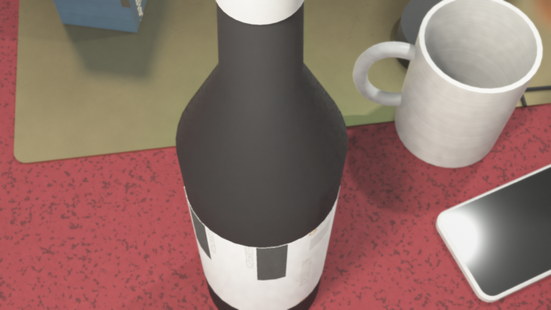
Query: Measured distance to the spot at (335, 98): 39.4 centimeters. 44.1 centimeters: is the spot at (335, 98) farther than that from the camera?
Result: No.
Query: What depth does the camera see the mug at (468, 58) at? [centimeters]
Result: Approximately 37.6 centimeters.
